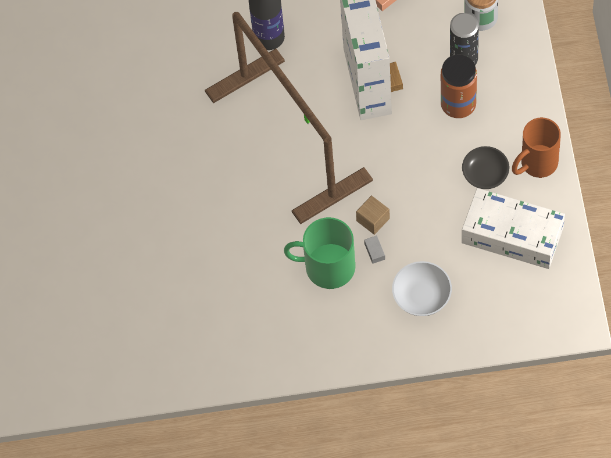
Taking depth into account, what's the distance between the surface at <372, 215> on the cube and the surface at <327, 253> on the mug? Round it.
Roughly 0.1 meters.
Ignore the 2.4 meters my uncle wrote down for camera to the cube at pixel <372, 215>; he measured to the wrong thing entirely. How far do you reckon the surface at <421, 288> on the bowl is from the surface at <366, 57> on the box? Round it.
They're about 0.4 meters apart.
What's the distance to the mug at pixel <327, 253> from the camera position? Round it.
Depth: 4.8 meters.
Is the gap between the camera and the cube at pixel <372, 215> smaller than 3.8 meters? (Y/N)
N
